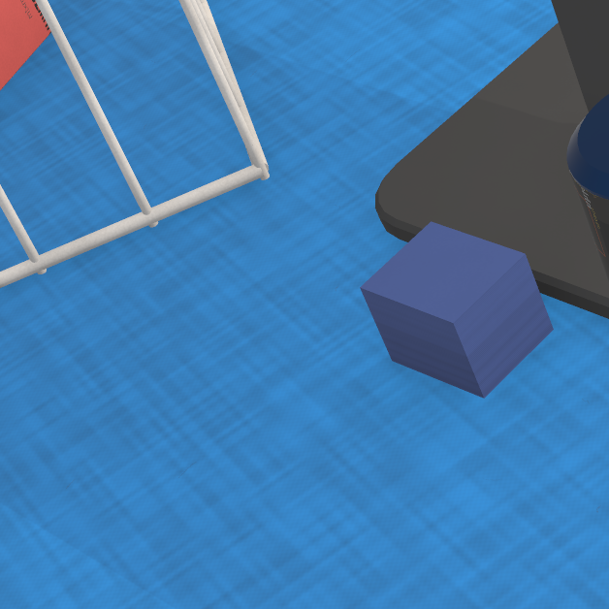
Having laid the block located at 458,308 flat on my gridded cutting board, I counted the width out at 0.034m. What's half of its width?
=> 0.017m
